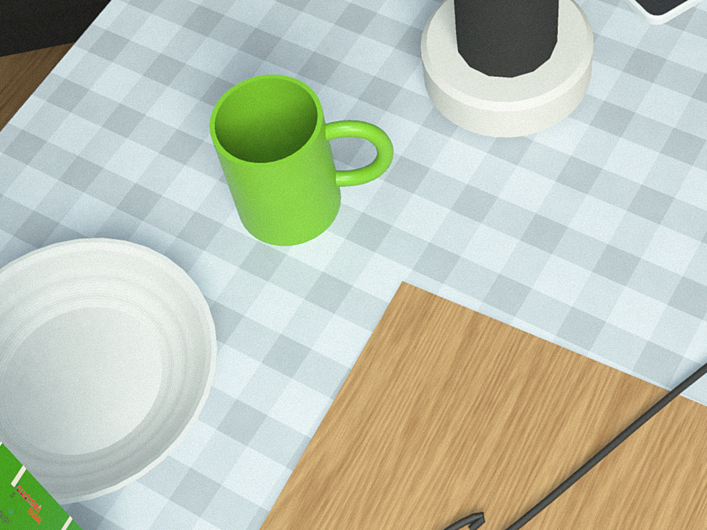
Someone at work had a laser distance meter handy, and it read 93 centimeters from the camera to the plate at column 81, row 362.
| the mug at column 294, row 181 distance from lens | 89.7 centimeters |
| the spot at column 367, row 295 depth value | 93.7 centimeters |
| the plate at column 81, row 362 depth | 93 centimeters |
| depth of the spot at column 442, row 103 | 99 centimeters |
